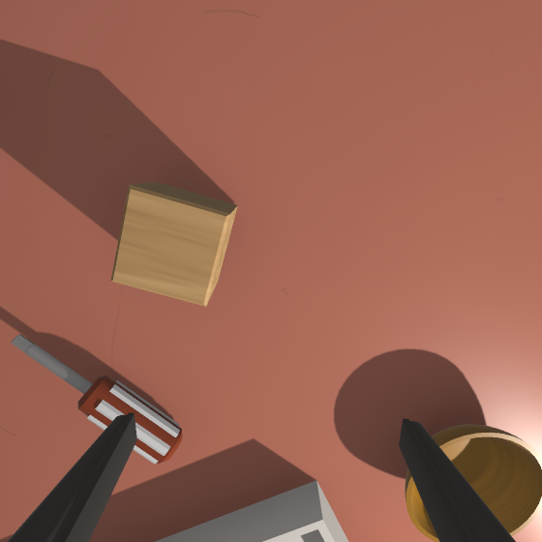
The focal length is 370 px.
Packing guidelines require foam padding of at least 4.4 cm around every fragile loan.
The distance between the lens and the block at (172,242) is 16.8 cm.
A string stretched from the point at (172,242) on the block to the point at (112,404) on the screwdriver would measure 11.4 cm.
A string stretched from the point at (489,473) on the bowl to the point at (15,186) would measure 34.4 cm.
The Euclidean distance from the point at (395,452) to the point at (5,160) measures 29.7 cm.
